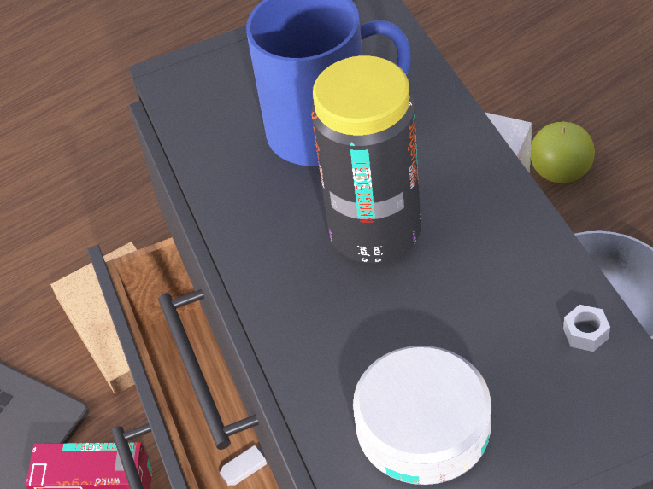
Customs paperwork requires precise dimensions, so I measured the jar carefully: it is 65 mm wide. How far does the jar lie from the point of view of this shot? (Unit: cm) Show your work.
True span = 6.5 cm (given)
Endpoints: (318, 165), (416, 153)
Apparent span = √((416 - 318)² + (165 - 153)²) = 99 px
Focal length ≈ 1220 px
Depth = focal length × true span / apparent span = 1220 × 6.5 / 99 = 80.1 cm
